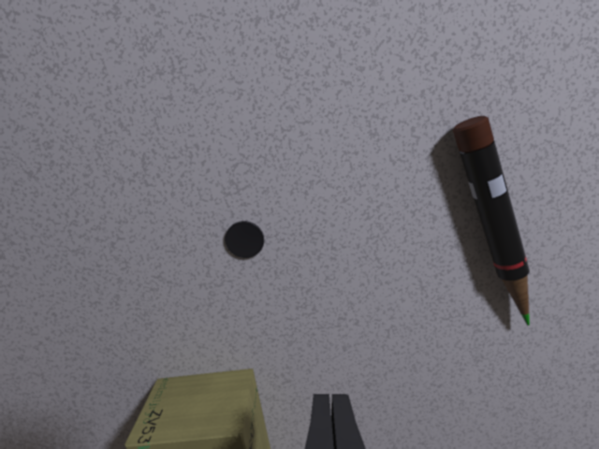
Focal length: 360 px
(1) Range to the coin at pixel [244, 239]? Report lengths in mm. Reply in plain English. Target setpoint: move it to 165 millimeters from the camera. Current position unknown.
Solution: Around 190 millimeters.
